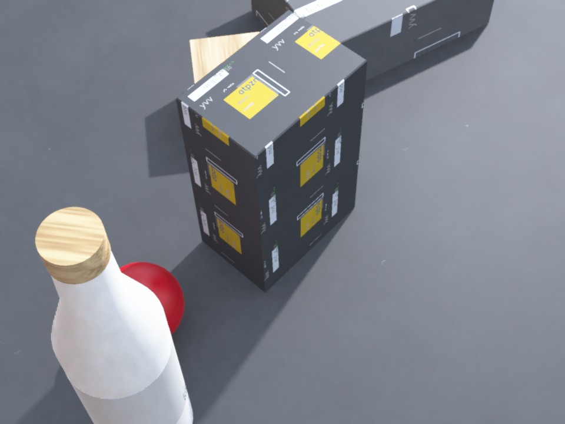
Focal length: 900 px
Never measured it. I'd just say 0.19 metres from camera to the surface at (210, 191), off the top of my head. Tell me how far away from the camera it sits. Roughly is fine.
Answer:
roughly 0.58 metres
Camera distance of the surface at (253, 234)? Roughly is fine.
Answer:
roughly 0.58 metres
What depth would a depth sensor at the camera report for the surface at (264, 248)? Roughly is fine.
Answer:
roughly 0.59 metres
